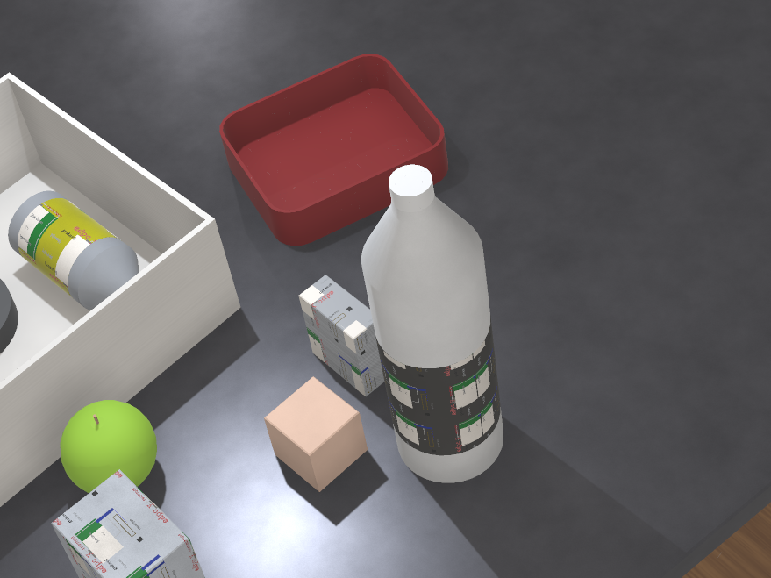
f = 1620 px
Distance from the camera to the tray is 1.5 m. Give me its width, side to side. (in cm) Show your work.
Distance from the camera ≈ 150.0 cm (given)
Edges: (244, 190), (425, 105)
Size in pixels = √((425 - 244)² + (190 - 105)²) = 200 px
Real size = distance from the camera × size in pixels / focal length = 150.0 × 200 / 1620 = 18.5 cm
